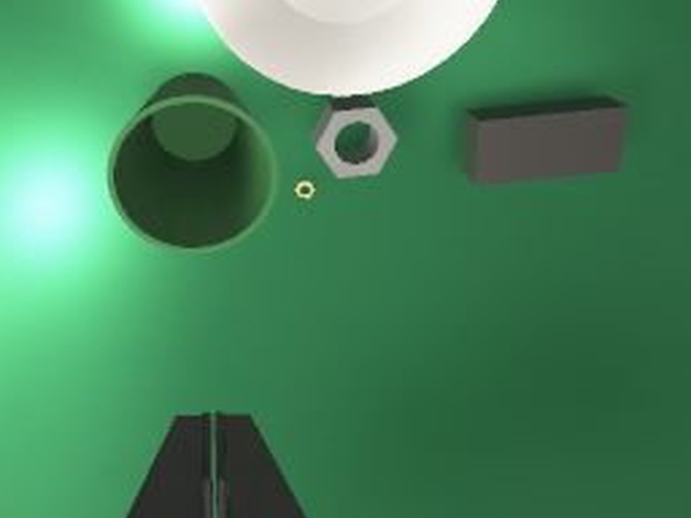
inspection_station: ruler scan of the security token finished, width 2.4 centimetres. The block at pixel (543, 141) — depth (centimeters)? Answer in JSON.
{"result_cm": 37.7}
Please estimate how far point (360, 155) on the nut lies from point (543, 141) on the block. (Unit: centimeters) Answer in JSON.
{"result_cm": 9.8}
